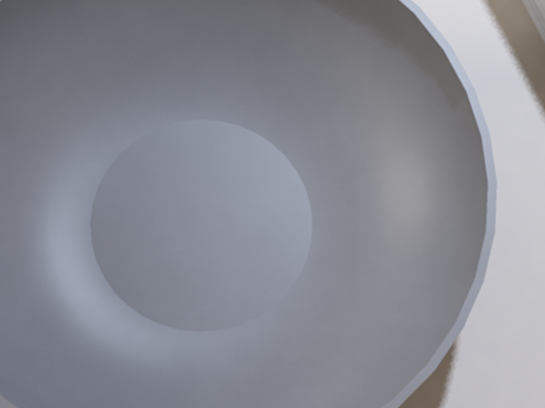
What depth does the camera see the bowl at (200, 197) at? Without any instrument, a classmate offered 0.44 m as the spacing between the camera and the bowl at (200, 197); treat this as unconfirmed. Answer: The bowl at (200, 197) has a depth from the camera of 0.554 m.
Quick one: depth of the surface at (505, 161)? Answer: The camera sees the surface at (505, 161) at a depth of 0.567 m.
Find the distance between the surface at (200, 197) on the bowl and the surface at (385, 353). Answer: A string stretched from the surface at (200, 197) on the bowl to the surface at (385, 353) would measure 0.091 m.
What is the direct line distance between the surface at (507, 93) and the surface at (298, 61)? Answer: A straight line from the surface at (507, 93) to the surface at (298, 61) would be 0.08 m long.
